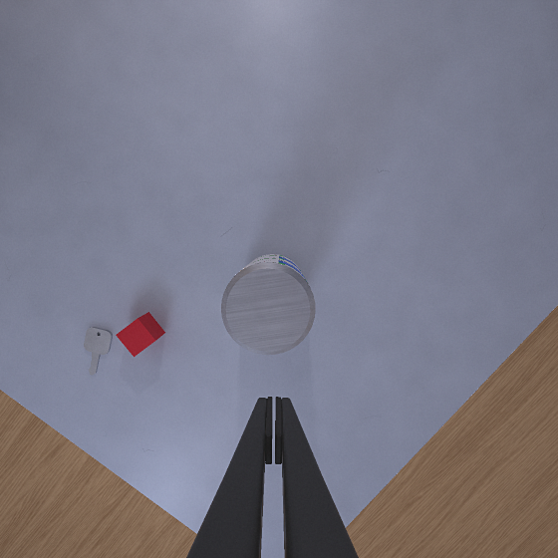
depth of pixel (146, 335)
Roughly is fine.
I'd say 33 cm.

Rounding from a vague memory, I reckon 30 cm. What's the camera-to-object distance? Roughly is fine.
About 33 cm from the camera.

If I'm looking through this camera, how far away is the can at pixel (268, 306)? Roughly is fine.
Estimated at 23 cm.

